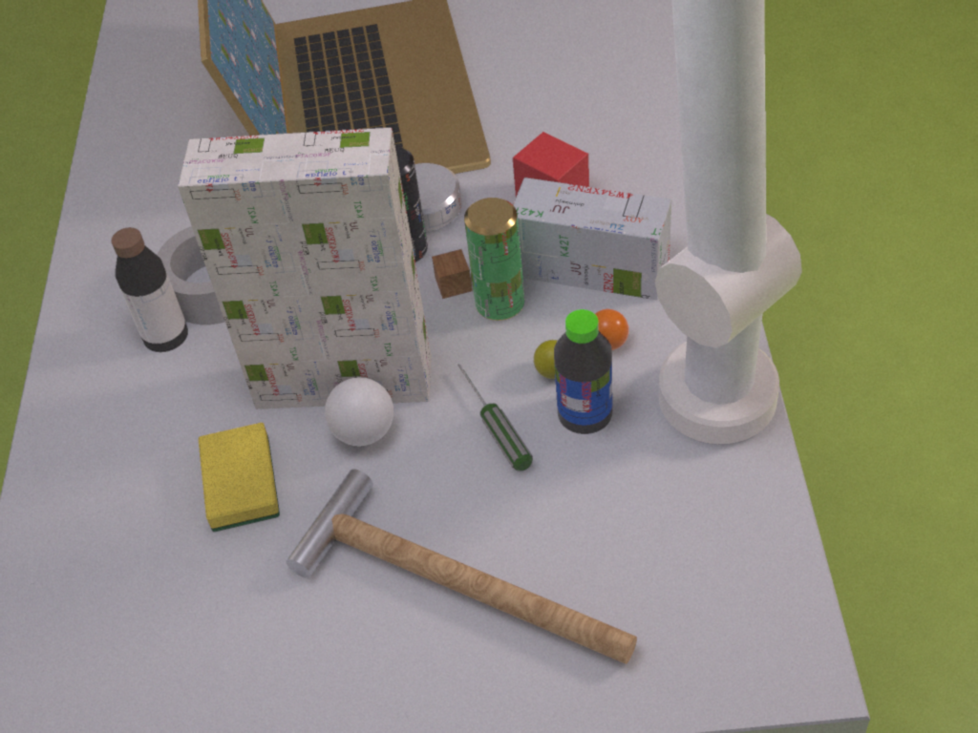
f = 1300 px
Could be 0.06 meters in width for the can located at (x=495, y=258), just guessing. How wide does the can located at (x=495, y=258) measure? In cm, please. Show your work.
Depth ≈ 131.0 cm
Edges: (469, 261), (521, 256)
Size in pixels = √((521 - 469)² + (261 - 256)²) = 52 px
Real size = depth × size in pixels / focal length = 131.0 × 52 / 1300 = 5.2 cm
